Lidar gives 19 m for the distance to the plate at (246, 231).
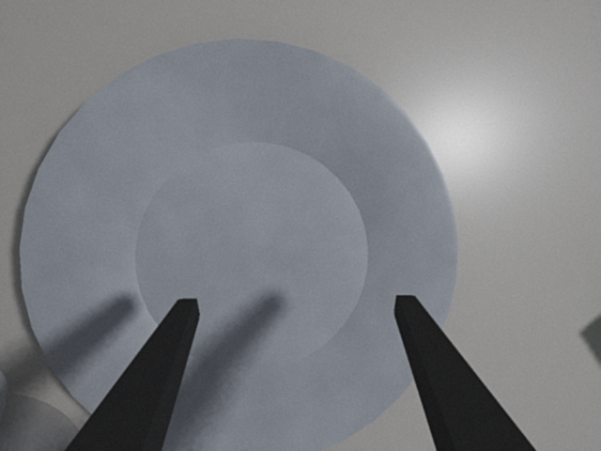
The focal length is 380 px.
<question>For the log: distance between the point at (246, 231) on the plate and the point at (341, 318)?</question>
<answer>Approx. 7 centimeters.</answer>
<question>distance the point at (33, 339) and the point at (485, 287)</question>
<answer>Approx. 23 centimeters.</answer>
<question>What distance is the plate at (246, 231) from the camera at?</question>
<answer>It looks closer to 19 centimeters, so I'd double-check that 19 m.</answer>
